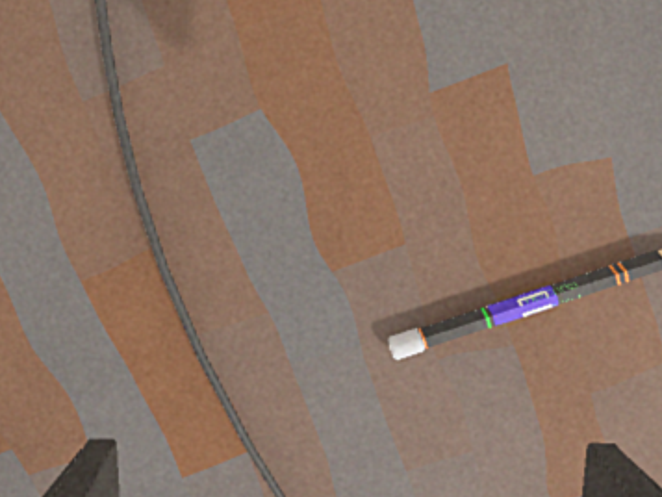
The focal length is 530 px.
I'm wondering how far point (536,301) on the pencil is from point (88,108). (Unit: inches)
7
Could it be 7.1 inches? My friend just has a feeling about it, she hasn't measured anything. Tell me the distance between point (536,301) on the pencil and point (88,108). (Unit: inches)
7
